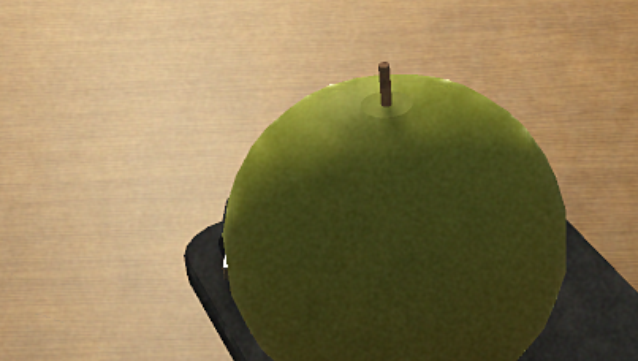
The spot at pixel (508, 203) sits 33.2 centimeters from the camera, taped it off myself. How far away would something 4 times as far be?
Going by the figure you gave, it's 132.8 centimeters.
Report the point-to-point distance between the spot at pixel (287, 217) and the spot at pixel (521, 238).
Straight line: 5.2 centimeters.
